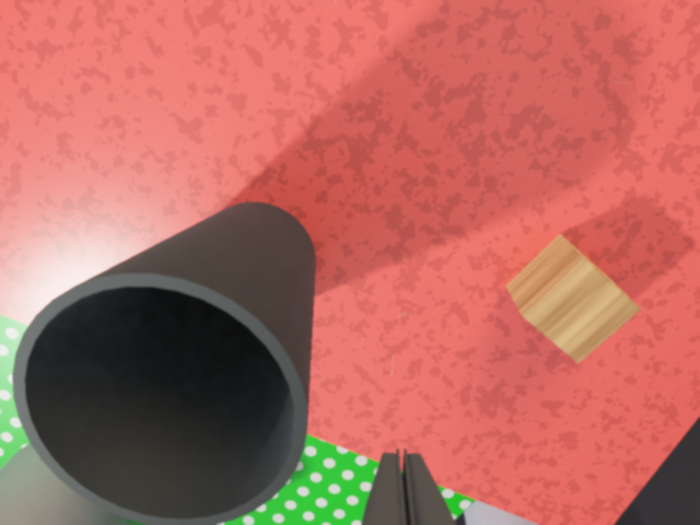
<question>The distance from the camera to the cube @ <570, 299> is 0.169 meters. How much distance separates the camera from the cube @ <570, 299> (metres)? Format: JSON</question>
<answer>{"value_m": 0.169}</answer>
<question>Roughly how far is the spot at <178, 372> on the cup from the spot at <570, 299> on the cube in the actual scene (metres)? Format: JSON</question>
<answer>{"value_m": 0.119}</answer>
